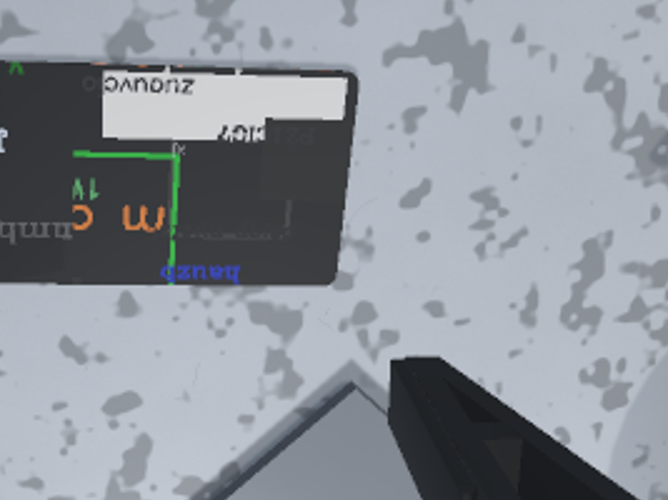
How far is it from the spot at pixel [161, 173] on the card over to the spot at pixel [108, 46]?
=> 3.2 centimeters
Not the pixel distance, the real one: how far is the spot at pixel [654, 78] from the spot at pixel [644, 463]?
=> 11.1 centimeters
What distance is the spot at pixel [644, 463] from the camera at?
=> 25.4 centimeters
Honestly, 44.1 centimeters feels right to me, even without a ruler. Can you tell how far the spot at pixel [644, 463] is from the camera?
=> 25.4 centimeters
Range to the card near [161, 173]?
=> 18.2 centimeters
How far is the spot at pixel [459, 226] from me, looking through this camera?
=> 20.8 centimeters
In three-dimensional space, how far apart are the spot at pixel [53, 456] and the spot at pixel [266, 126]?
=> 10.3 centimeters
